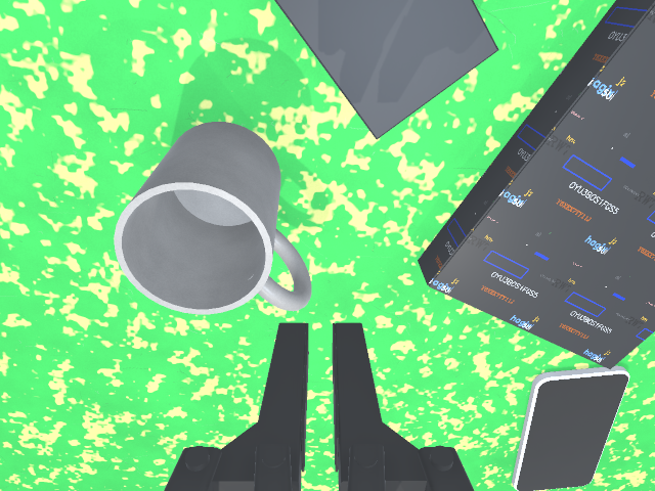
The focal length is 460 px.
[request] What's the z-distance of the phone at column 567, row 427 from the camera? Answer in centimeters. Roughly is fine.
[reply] 38 cm
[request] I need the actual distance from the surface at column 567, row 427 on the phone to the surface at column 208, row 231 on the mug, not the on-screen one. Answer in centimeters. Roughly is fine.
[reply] 34 cm
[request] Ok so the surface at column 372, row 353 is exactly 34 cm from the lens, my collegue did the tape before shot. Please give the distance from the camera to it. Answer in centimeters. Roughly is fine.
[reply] 34 cm
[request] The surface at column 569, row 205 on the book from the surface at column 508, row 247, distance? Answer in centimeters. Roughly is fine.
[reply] 4 cm
